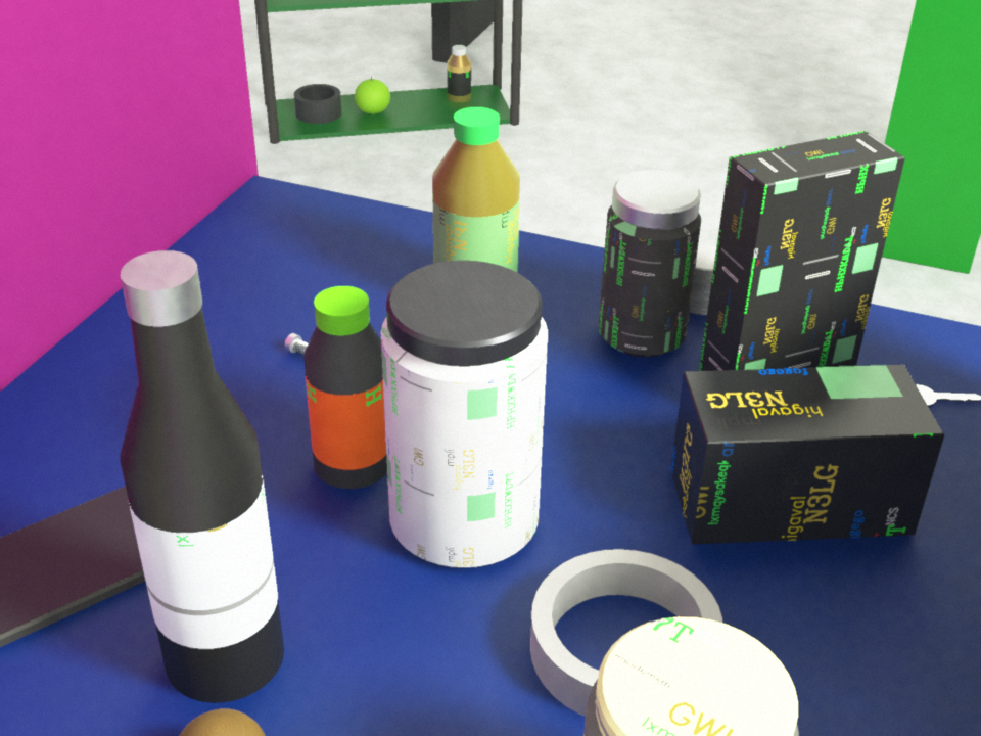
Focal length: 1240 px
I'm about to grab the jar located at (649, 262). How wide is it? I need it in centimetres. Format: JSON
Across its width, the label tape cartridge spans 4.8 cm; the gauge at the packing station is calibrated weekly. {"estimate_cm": 5.9}
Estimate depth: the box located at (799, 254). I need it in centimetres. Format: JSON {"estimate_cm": 72.4}
